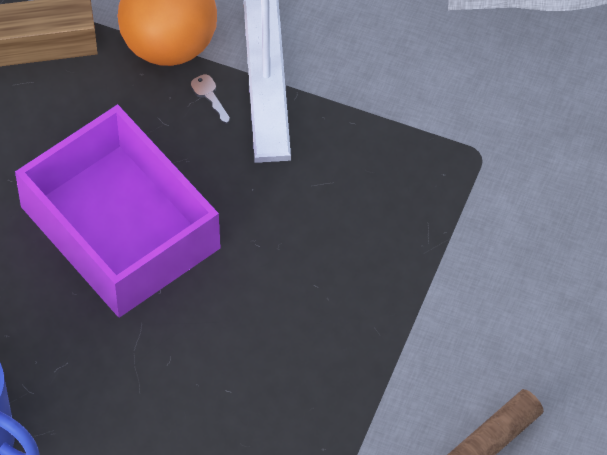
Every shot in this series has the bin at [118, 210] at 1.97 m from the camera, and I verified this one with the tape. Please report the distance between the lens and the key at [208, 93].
approx. 2.02 m
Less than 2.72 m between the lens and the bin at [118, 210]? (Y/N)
Y
